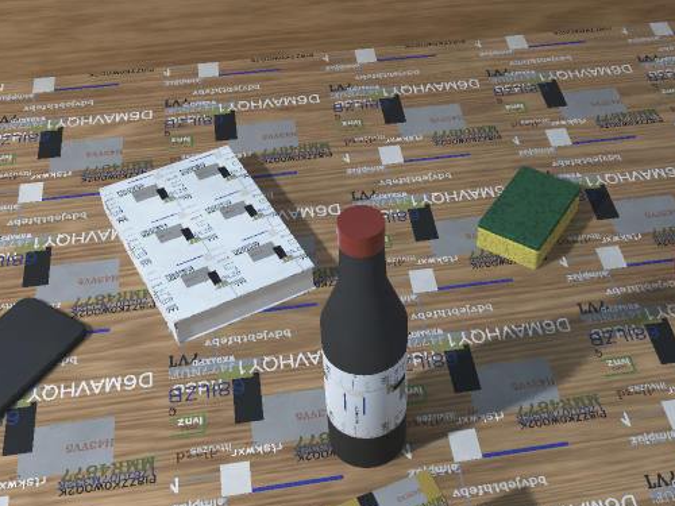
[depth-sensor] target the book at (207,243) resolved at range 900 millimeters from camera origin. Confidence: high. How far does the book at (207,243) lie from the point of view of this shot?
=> The stated value is 900 millimeters.
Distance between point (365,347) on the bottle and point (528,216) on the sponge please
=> I get 302 millimeters.
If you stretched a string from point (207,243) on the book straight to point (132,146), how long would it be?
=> Straight line: 197 millimeters.
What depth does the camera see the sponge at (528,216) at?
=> 906 millimeters.
